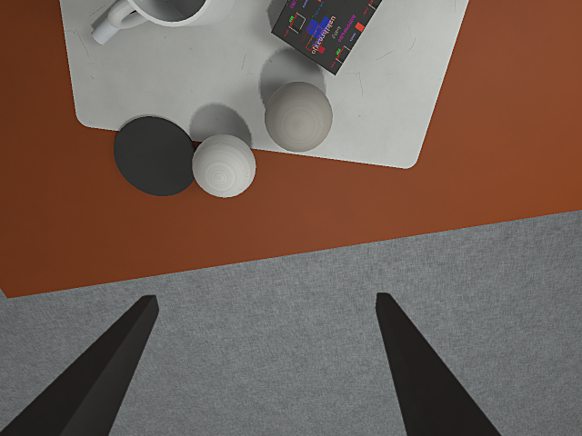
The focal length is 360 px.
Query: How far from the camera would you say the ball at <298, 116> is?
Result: roughly 337 mm
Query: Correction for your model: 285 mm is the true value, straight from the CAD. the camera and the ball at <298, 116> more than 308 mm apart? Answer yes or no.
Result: no
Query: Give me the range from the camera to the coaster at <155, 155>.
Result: roughly 356 mm
